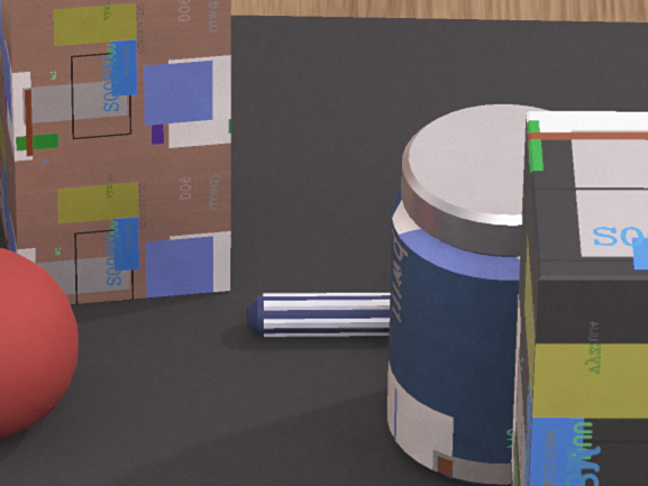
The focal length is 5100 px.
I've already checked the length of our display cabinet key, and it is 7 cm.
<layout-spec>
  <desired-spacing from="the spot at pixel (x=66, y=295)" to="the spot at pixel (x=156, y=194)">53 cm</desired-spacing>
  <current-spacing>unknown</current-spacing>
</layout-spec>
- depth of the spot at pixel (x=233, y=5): 336 cm.
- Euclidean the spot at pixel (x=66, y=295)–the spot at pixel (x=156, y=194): 5 cm.
